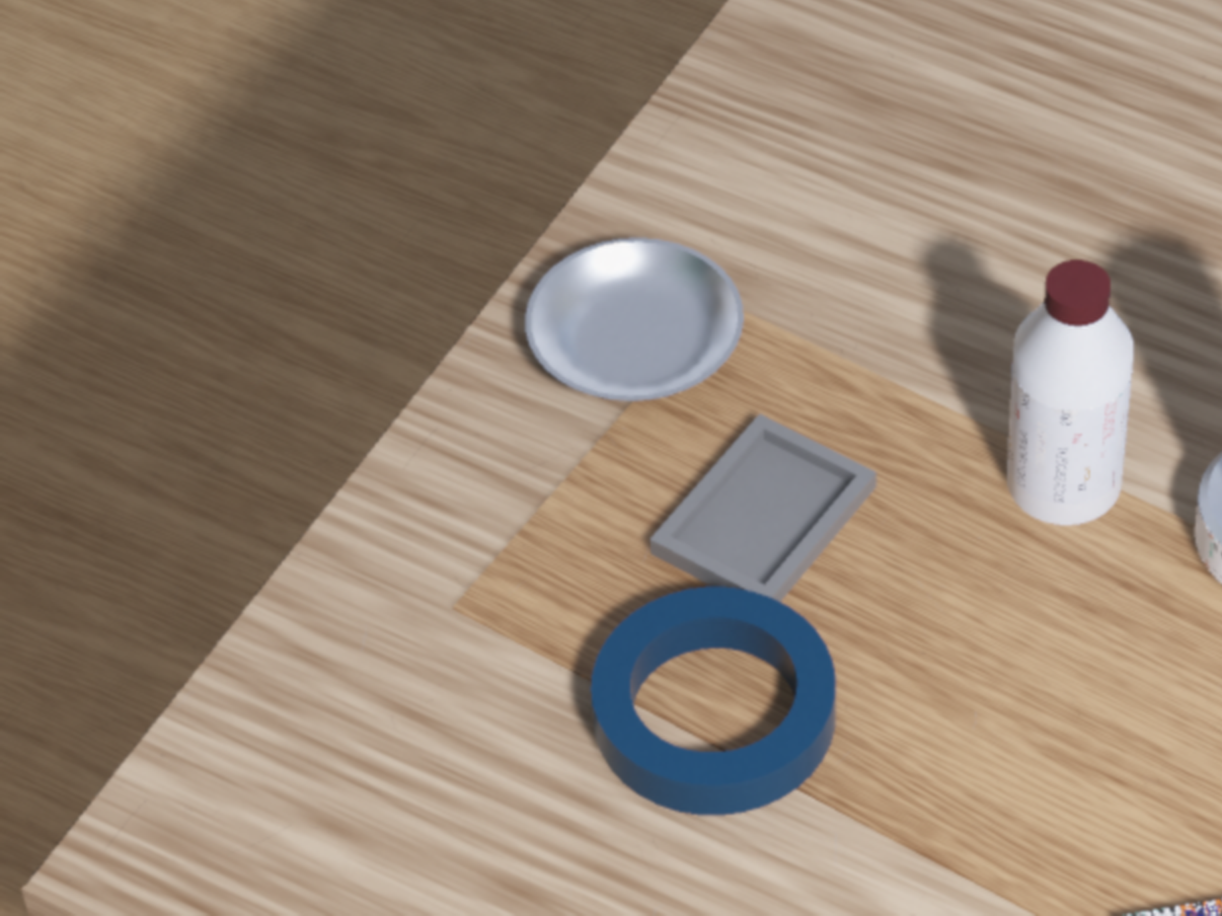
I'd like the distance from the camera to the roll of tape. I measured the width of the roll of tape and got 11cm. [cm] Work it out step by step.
Physical size = 11.0 cm (your figure)
Opposite edges: (592, 702), (835, 702)
Apparent size = 835 − 592 = 243 px
Focal length ≈ 3780 px
Depth = focal length × physical size / apparent size = 3780 × 11.0 / 243 = 171.1 cm
